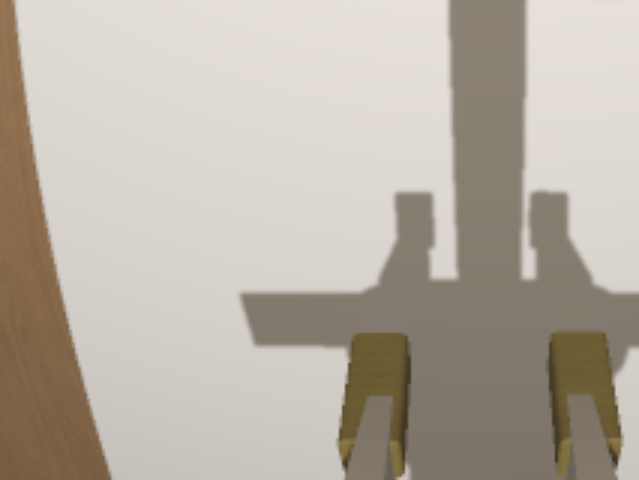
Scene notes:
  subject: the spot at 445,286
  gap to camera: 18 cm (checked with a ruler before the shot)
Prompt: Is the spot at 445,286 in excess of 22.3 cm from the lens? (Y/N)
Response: N

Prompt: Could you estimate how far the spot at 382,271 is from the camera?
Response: About 18 cm

